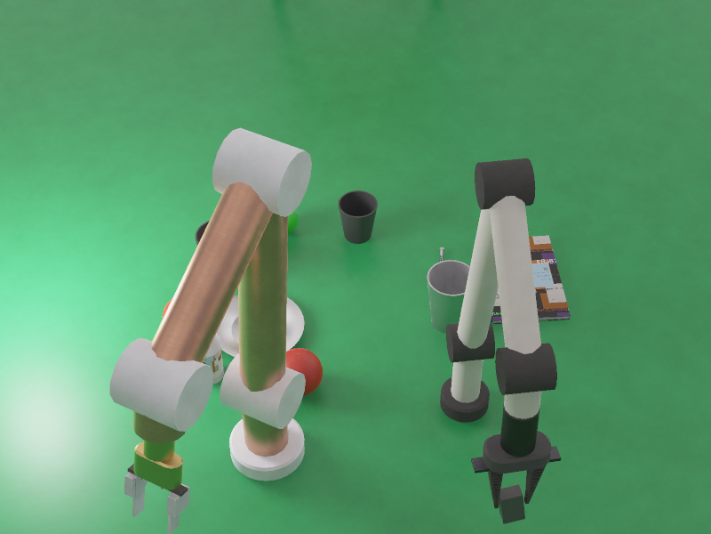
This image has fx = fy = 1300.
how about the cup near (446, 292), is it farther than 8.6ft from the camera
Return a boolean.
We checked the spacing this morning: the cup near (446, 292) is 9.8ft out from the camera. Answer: true
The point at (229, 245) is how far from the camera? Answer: approx. 7.1ft
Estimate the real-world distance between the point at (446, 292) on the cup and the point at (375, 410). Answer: approx. 1.1ft
